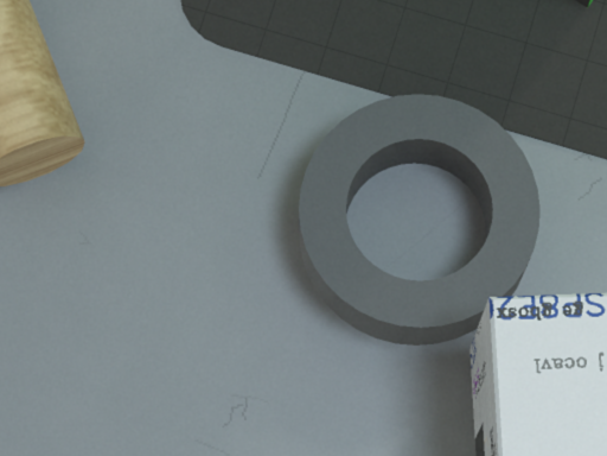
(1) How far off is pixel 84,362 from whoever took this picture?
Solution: 19 in
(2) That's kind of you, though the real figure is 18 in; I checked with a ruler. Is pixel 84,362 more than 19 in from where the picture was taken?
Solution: no
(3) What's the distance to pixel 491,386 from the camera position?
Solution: 16 in
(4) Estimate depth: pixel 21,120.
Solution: 18 in
